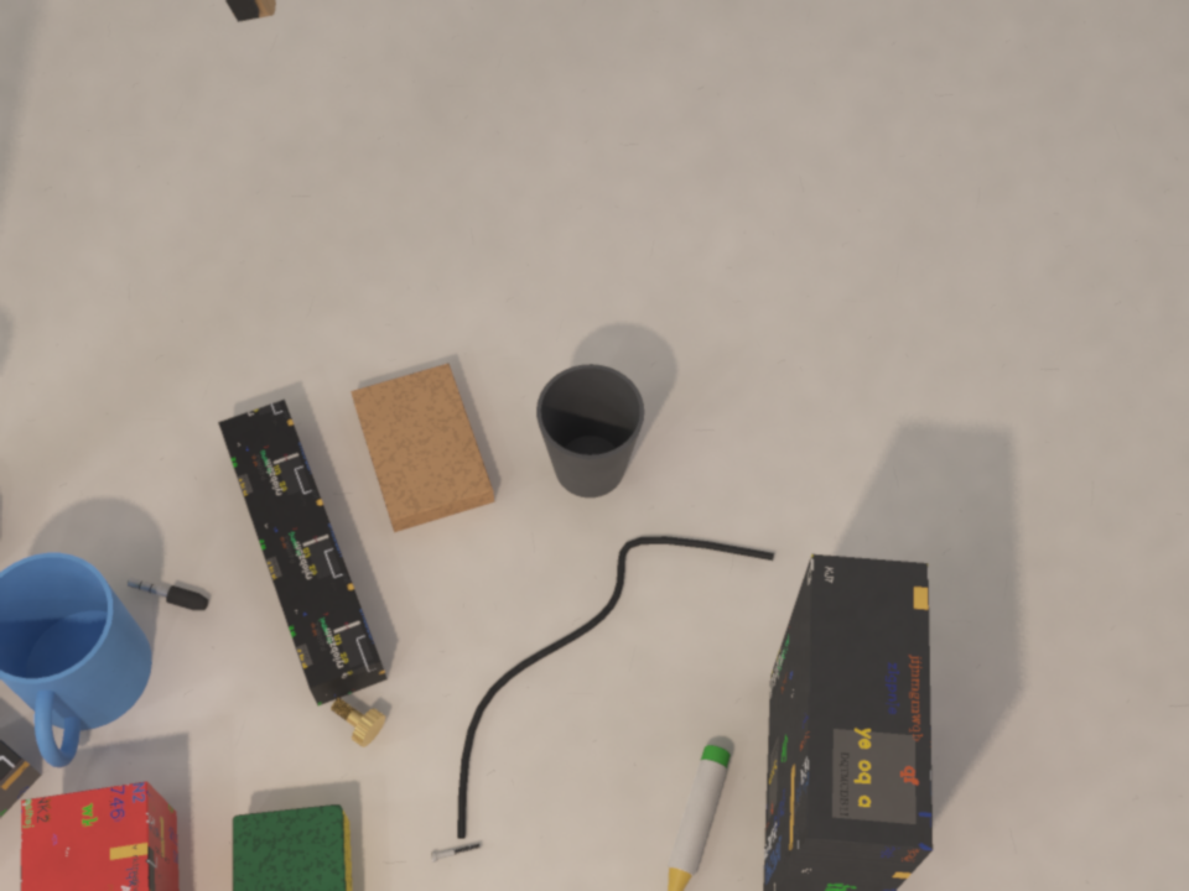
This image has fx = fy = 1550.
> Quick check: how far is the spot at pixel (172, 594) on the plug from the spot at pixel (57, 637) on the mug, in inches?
3.1 inches
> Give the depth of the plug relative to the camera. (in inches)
39.9 inches
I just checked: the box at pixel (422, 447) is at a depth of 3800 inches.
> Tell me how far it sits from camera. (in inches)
I think there's been a mix-up: it looks like 41.6 inches, not 3800 inches.
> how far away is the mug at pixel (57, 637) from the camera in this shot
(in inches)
39.7 inches
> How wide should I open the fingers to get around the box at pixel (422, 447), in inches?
2.8 inches
